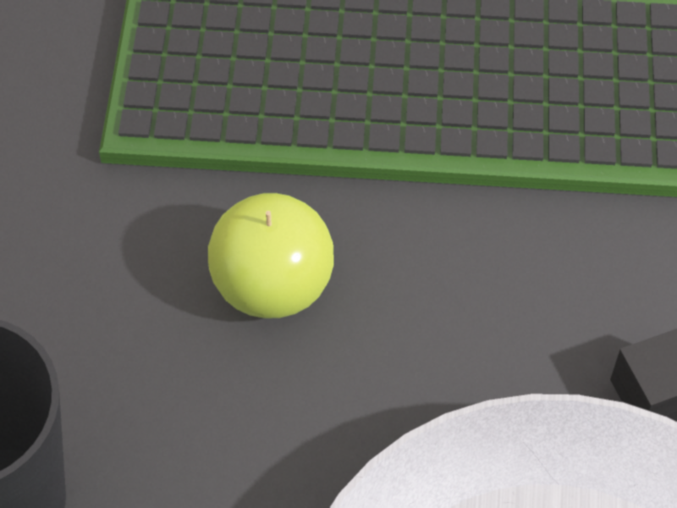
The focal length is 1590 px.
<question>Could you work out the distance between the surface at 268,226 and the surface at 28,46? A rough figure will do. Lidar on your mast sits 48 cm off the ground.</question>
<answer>22 cm</answer>
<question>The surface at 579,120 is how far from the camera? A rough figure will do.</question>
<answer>85 cm</answer>
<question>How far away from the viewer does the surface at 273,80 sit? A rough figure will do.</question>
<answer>86 cm</answer>
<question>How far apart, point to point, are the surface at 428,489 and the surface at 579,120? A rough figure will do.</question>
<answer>23 cm</answer>
